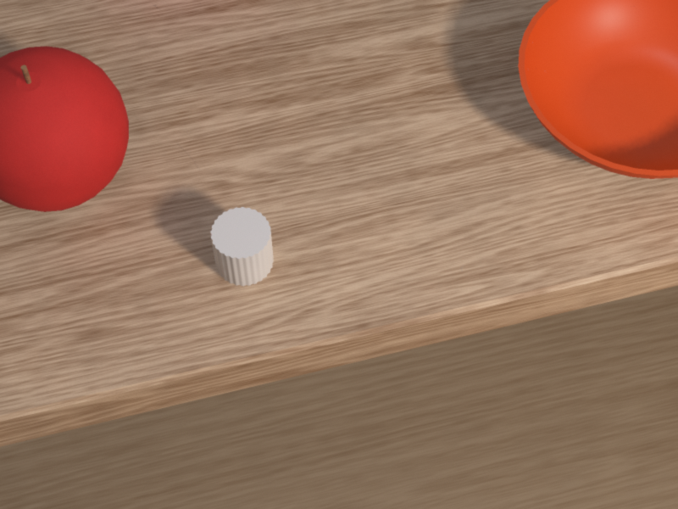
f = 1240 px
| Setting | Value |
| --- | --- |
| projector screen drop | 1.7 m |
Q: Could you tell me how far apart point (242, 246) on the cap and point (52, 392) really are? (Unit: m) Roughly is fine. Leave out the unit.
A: 0.11
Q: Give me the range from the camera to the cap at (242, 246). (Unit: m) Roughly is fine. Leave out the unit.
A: 0.57
